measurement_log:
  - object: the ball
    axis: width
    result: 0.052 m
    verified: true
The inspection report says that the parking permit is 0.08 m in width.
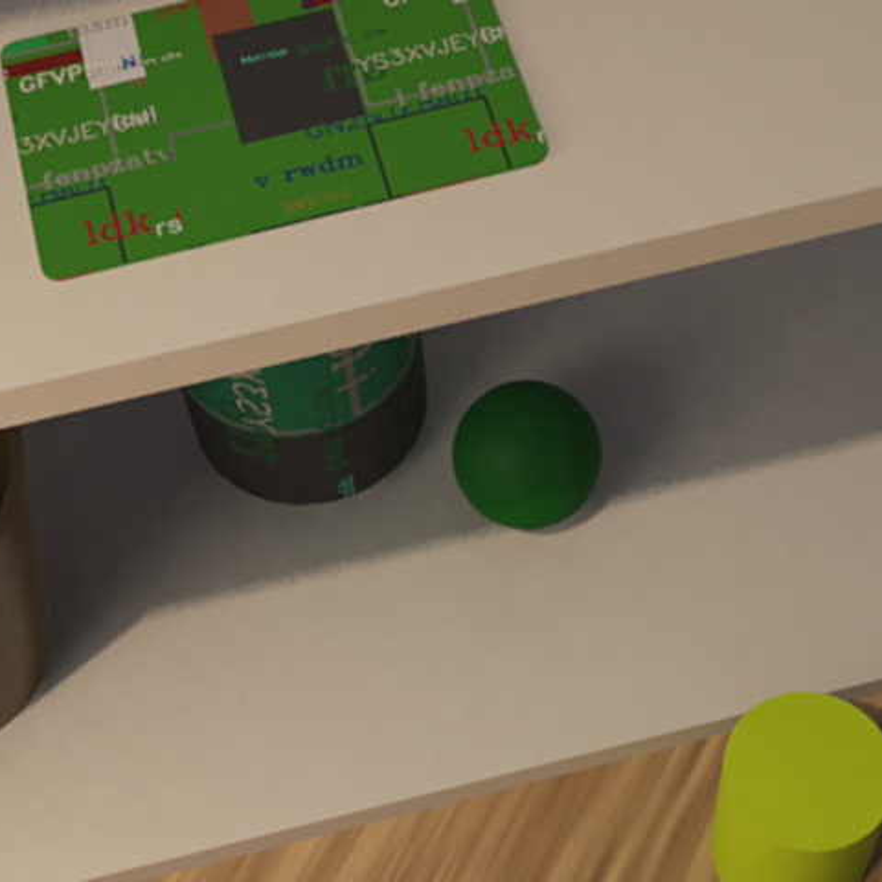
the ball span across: 0.052 m
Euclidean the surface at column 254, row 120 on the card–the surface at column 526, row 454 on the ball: 0.246 m
